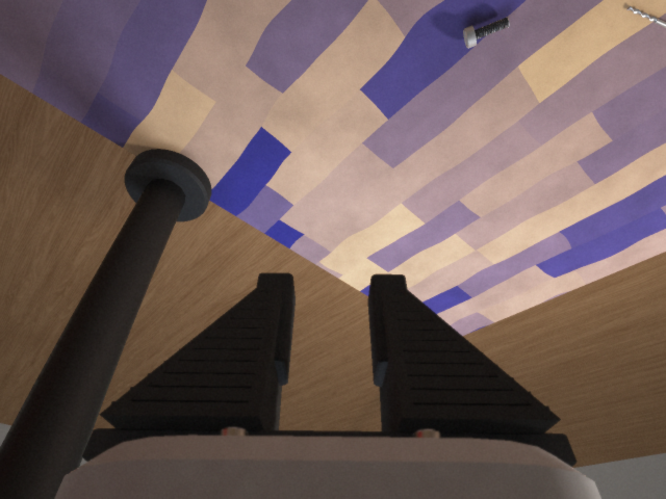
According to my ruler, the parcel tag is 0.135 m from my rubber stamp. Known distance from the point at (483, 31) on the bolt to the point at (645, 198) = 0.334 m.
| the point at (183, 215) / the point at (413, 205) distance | 0.309 m |
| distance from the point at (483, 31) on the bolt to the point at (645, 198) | 0.334 m |
